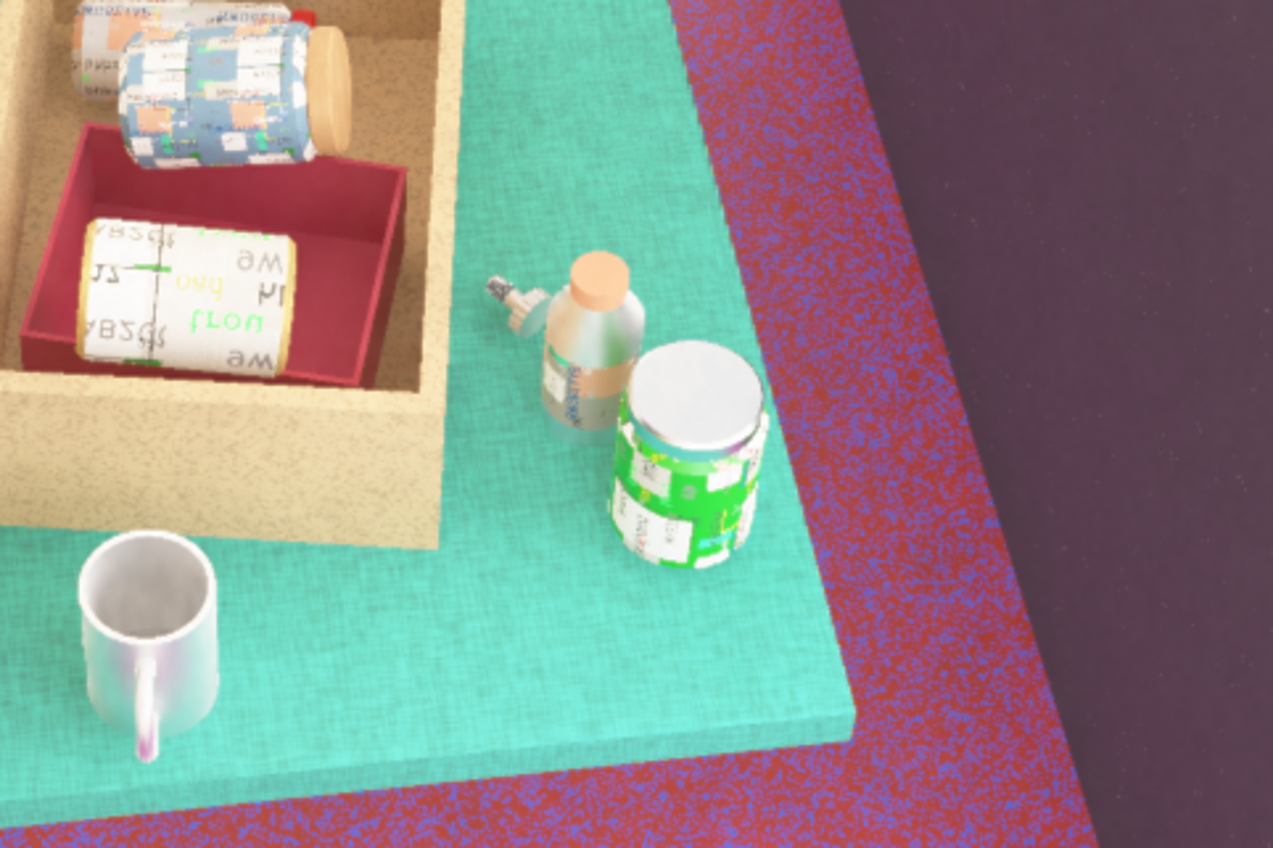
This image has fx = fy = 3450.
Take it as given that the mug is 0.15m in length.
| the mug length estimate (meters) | 0.15 |
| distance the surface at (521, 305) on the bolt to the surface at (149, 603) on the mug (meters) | 0.37 |
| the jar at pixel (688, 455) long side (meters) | 0.16 |
